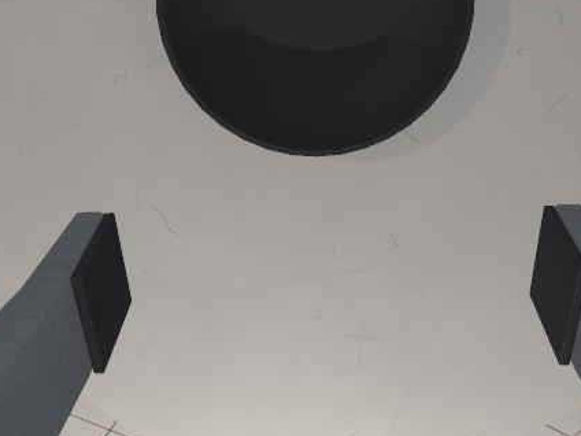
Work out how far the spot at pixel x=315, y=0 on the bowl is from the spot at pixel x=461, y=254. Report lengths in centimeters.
16.7 centimetres.

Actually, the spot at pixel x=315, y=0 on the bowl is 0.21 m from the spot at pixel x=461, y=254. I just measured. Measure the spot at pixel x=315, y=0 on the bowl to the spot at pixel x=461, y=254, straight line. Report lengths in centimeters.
21 centimetres.

